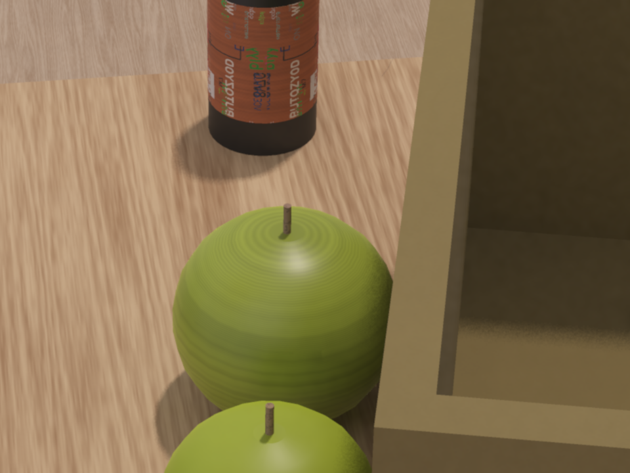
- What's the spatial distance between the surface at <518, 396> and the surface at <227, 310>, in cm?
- About 11.1cm
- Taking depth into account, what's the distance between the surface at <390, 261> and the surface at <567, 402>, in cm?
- About 9.9cm
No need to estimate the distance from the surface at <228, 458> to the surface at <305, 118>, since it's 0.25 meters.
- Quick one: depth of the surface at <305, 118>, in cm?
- About 84.6cm
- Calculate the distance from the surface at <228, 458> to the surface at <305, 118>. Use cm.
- 25cm
